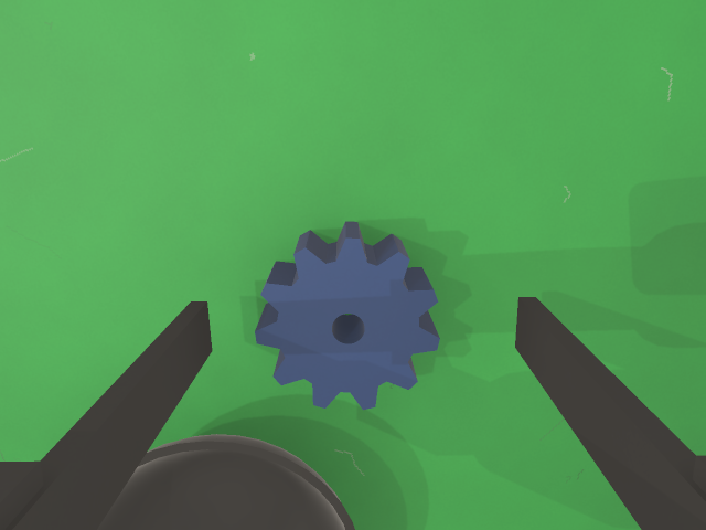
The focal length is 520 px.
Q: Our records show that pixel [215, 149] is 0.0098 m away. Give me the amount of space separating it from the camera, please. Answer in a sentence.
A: 0.0098 m can't be right. It looks like about 0.159 m.
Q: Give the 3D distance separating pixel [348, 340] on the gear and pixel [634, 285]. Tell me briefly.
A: Around 0.099 m.
